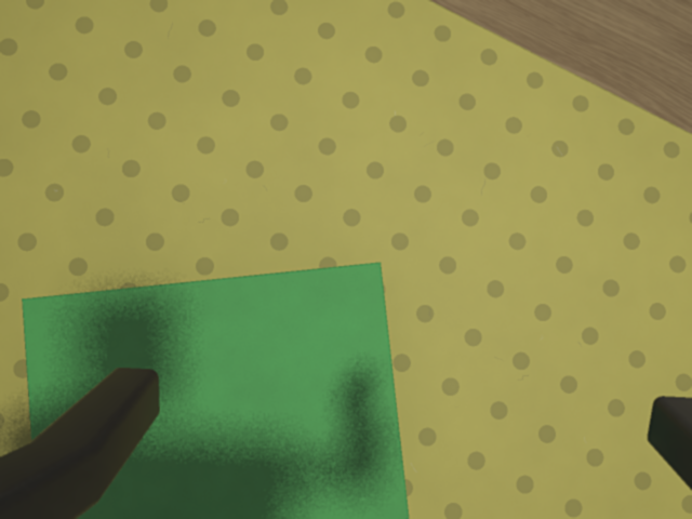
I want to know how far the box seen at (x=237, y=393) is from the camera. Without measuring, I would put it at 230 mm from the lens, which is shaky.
316 mm
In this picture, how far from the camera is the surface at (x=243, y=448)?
314 mm
